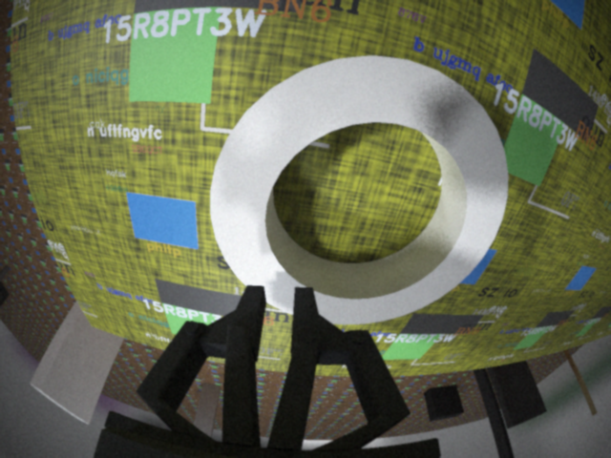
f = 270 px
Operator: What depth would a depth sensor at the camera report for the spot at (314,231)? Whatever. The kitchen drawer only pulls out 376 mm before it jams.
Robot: 124 mm
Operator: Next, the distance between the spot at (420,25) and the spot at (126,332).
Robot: 283 mm
